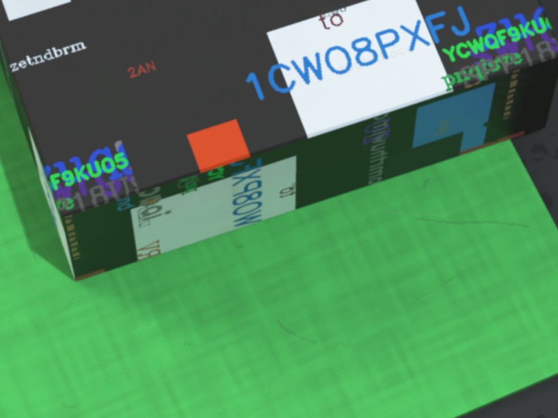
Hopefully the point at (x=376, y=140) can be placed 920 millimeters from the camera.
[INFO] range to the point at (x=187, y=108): 755 millimeters
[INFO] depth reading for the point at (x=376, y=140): 773 millimeters
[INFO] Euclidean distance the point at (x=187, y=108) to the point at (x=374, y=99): 58 millimeters
